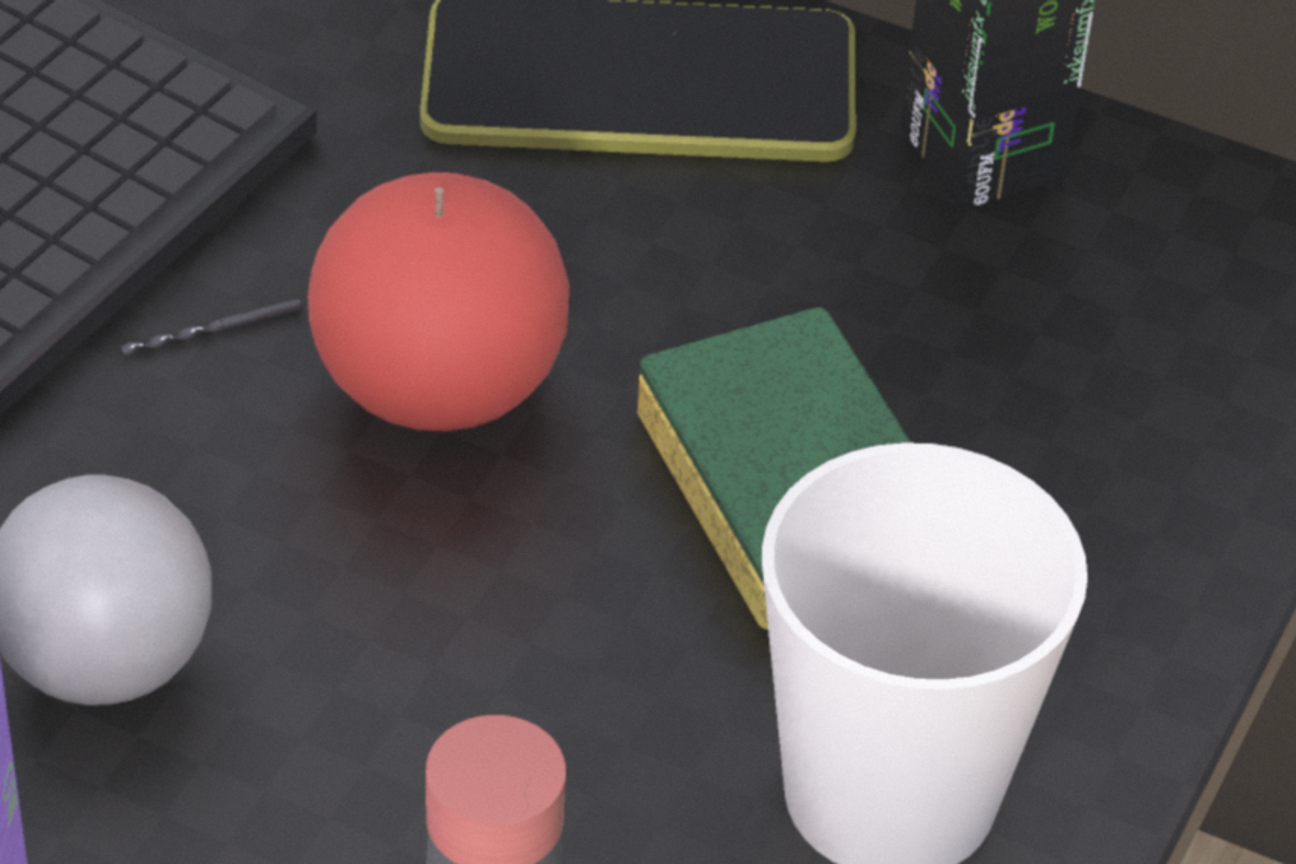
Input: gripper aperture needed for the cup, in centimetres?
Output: Roughly 8 cm.
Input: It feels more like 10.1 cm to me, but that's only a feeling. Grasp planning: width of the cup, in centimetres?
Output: Roughly 8 cm.
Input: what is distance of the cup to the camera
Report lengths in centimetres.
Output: Roughly 110.6 cm.
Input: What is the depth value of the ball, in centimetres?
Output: Roughly 109.1 cm.
